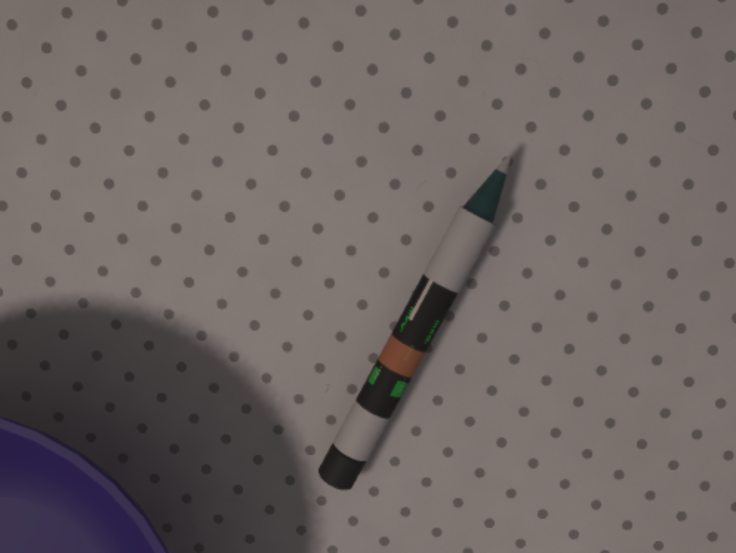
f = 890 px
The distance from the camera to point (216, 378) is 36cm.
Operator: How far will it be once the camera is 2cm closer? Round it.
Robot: 34cm
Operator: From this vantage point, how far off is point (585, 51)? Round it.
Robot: 33cm
